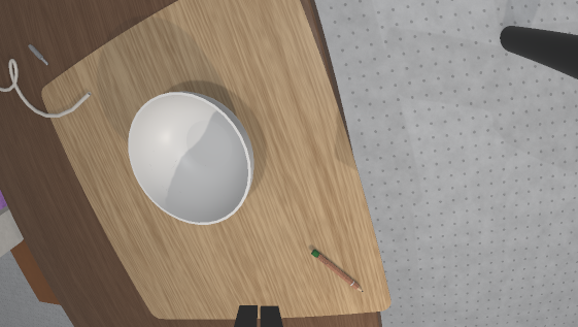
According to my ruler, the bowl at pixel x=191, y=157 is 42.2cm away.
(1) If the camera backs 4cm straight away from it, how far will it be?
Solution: 46.2cm
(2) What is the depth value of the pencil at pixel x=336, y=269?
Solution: 41.9cm
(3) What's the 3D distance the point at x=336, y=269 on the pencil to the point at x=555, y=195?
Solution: 107.3cm
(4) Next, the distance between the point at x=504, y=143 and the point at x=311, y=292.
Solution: 93.5cm
